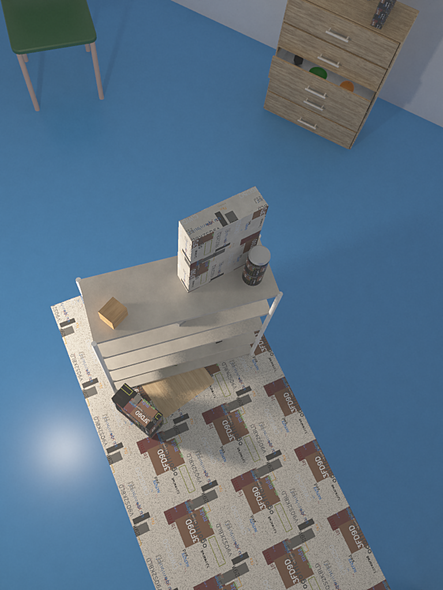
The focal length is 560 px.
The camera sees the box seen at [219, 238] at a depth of 1190 millimetres.
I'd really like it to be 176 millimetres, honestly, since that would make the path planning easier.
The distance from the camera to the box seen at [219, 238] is 1190 millimetres.
